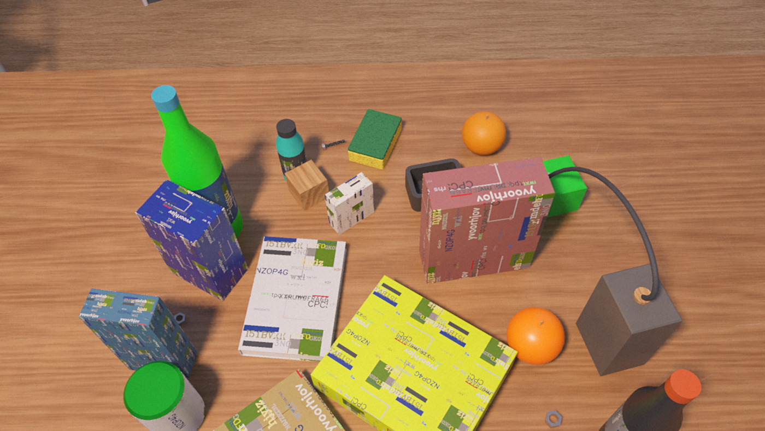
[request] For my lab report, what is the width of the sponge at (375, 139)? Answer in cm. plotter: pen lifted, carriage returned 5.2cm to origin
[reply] 7cm.
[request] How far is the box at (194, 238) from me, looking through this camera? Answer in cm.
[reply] 83.1cm.
